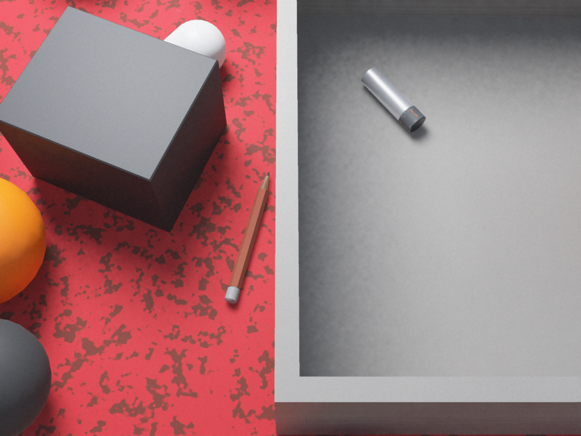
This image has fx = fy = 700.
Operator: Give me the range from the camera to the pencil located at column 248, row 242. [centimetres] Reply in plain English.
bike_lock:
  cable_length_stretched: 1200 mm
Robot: Close to 43.4 cm.
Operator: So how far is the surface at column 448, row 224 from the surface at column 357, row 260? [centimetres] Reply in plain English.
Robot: Estimated: 6.4 cm.
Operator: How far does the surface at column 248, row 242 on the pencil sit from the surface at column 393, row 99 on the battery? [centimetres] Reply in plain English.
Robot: Roughly 13.6 cm.
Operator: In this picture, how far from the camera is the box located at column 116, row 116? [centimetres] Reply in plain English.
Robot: It's about 39 cm away.
